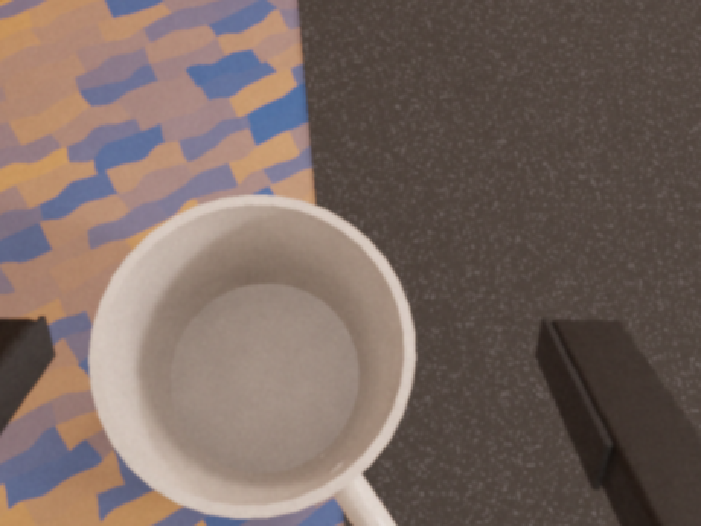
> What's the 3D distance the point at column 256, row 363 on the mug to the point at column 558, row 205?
Approx. 0.17 metres.
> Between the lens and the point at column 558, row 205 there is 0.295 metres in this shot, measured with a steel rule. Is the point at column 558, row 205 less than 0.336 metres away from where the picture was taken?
Yes.
